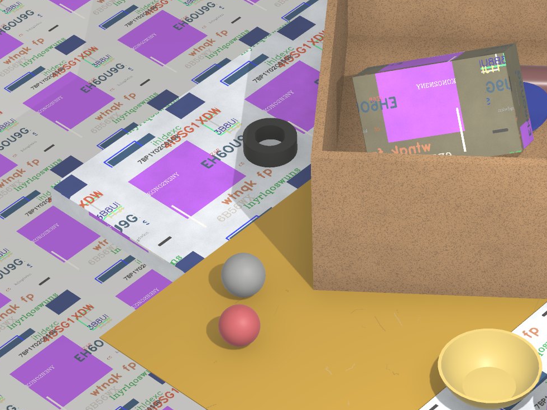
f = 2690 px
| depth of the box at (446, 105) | 2.6 m. |
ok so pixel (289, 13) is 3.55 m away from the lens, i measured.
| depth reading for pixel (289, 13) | 3.55 m. |
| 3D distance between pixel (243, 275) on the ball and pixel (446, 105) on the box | 0.24 m. |
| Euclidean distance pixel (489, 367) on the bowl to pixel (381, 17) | 0.46 m. |
